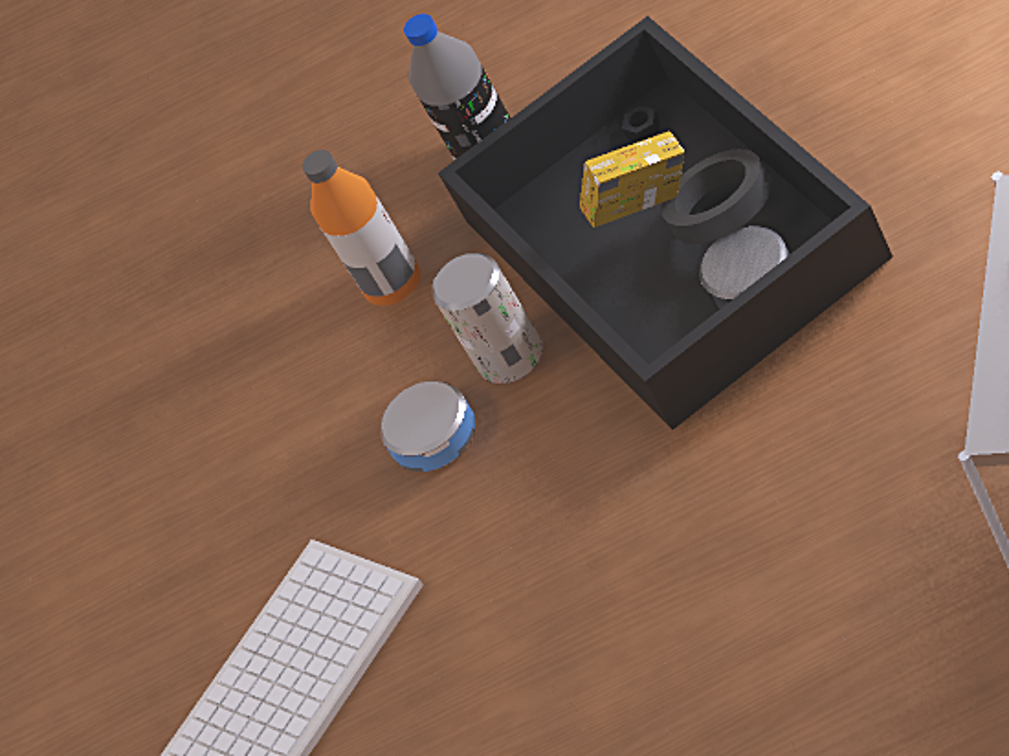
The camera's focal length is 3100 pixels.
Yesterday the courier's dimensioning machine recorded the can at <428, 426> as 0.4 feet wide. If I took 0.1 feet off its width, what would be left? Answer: 0.3 feet
